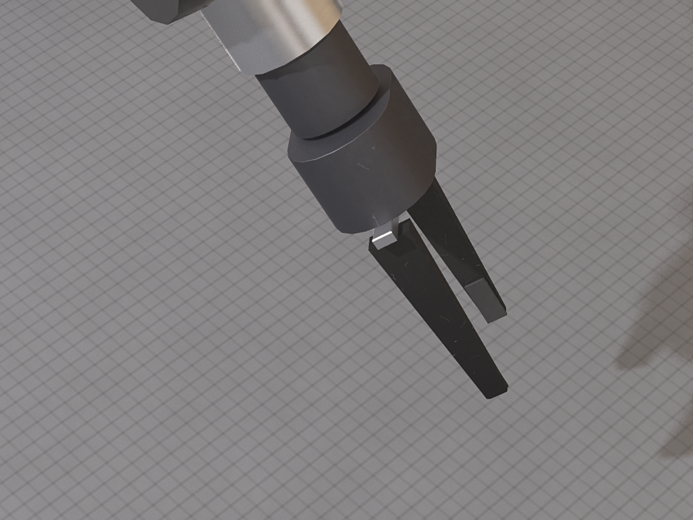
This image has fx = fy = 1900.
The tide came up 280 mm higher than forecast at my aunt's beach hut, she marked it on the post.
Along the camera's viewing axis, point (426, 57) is 1249 mm out.
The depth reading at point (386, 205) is 883 mm.
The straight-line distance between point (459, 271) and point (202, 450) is 175 mm.
